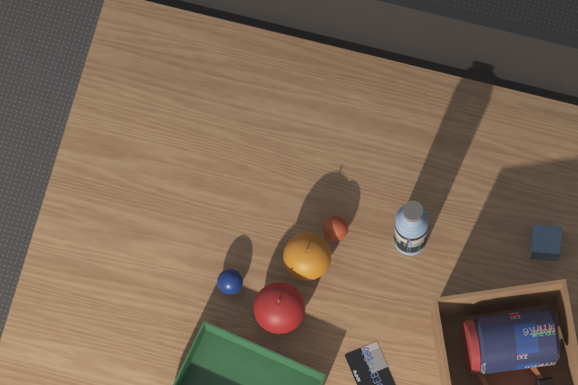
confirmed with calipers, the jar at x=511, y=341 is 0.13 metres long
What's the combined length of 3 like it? 0.39 metres
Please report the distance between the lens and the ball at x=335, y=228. approx. 3.33 metres
